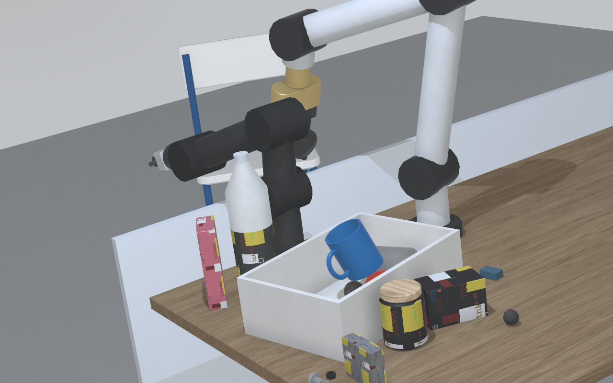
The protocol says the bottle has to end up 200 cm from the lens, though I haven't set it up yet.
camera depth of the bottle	234 cm.
